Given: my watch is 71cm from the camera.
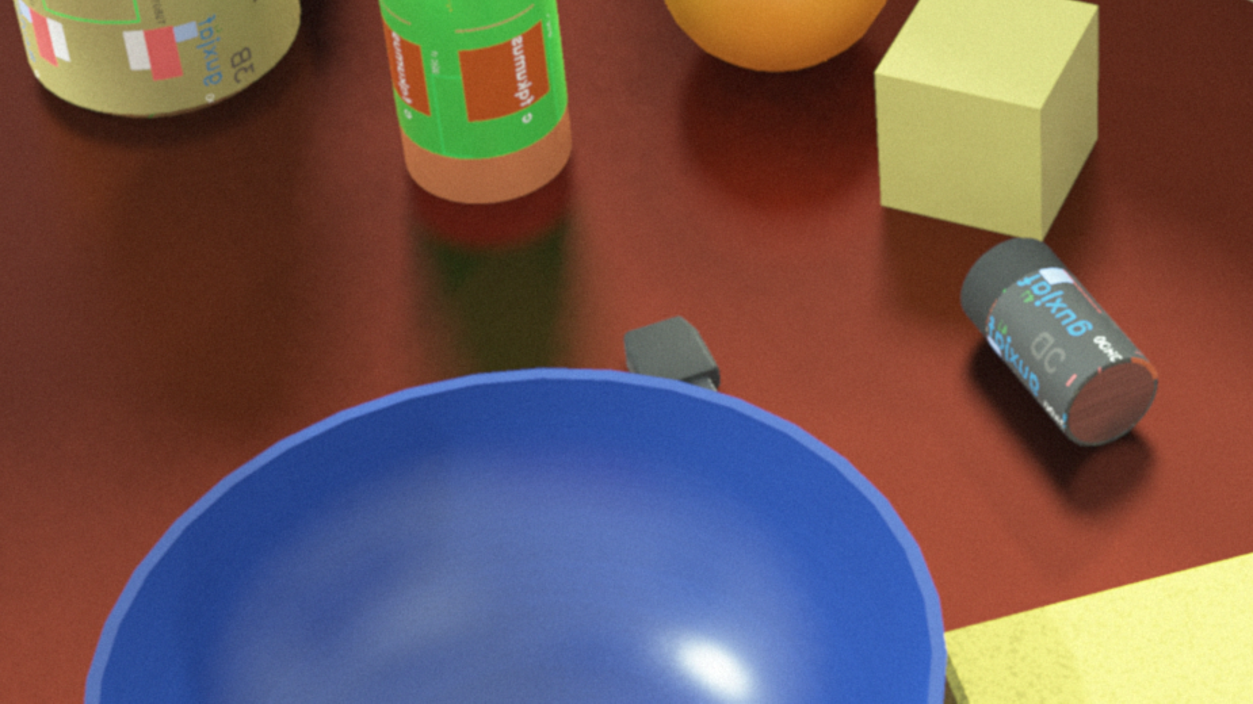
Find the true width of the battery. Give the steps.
Depth ≈ 83.4 cm
Edges: (1018, 374), (1100, 306)
Span in the image = sqrt((1100 - 1018)^2 + (374 - 306)^2) = 107 px
Focal length ≈ 3520 px
Actual span = depth * span in the image / focal length = 83.4 * 107 / 3520 = 2.5 cm
